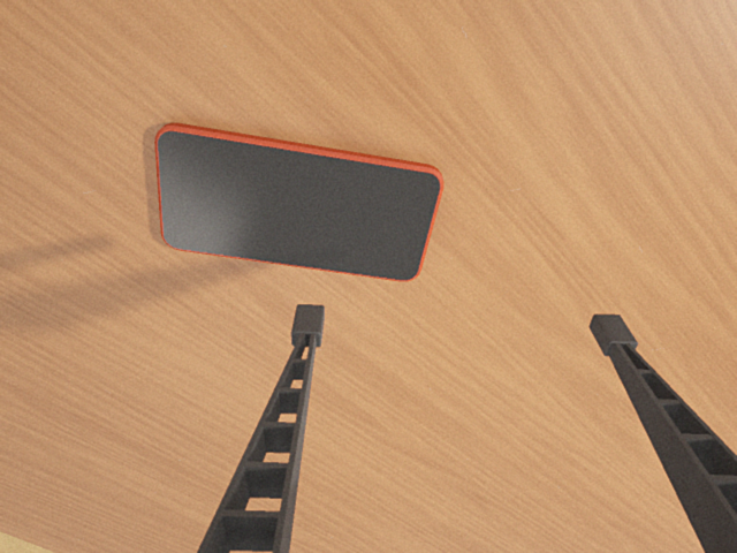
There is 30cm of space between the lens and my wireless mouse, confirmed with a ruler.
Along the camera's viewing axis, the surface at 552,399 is 34.2cm out.
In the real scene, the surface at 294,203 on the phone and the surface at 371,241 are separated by 4.5cm, point to point.
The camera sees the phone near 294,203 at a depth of 25.1cm.
